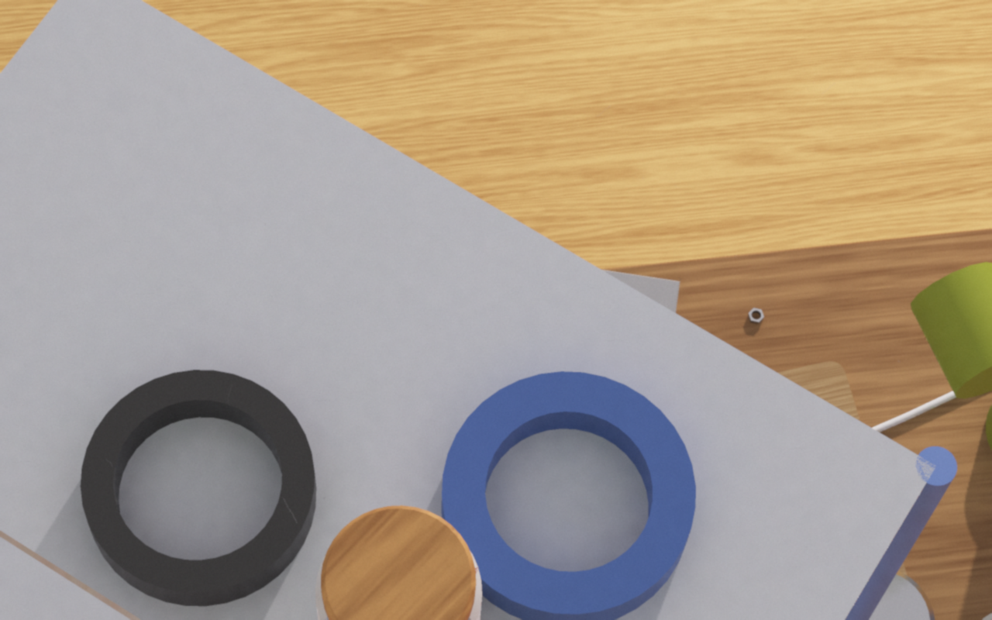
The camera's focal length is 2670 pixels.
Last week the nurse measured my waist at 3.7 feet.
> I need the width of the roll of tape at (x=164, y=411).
0.3 feet.
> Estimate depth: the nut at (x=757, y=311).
6.2 feet.
